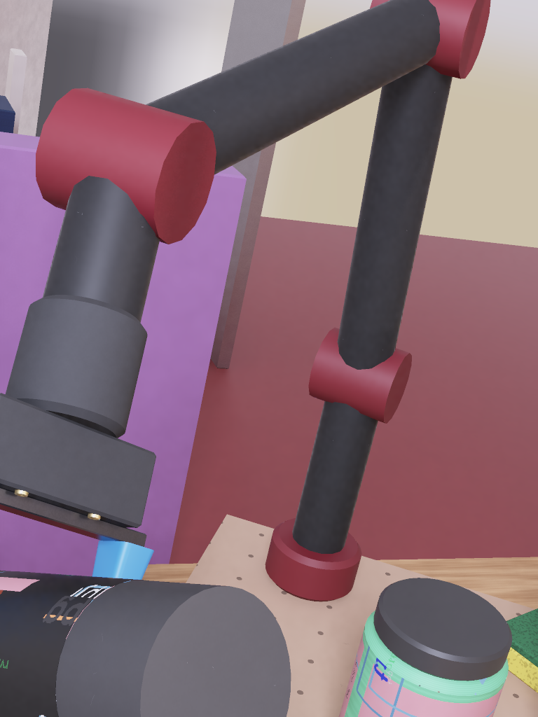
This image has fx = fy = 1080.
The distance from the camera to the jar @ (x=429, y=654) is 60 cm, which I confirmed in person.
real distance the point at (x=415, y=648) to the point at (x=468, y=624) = 4.5 cm
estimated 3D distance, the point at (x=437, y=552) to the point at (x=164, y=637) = 269.3 cm
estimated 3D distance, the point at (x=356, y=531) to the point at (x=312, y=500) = 213 cm
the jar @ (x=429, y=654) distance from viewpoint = 60 cm
